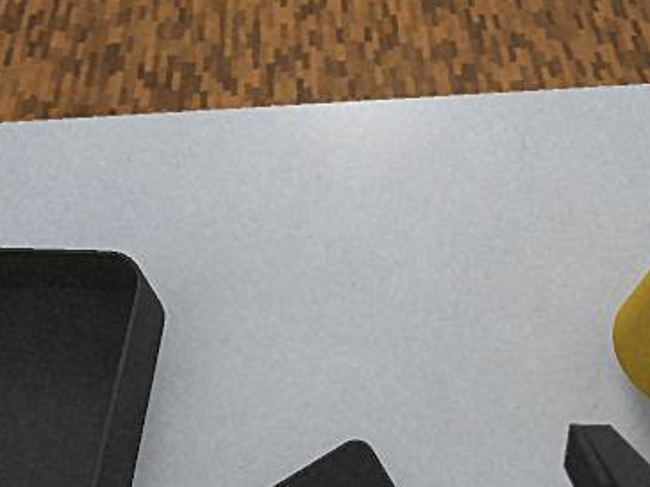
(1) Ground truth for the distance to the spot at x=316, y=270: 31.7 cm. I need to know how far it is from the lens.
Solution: 31.7 cm from the camera.
